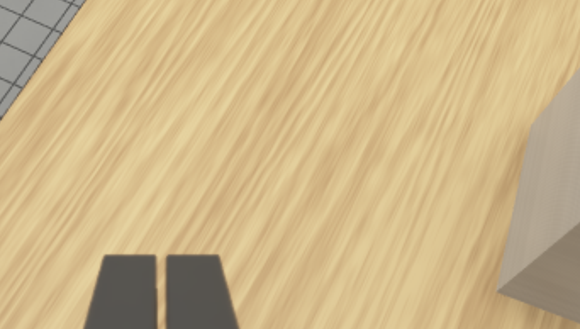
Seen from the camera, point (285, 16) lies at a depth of 7.9 inches.
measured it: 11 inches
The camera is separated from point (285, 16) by 11 inches.
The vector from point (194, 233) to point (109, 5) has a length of 3.5 inches.
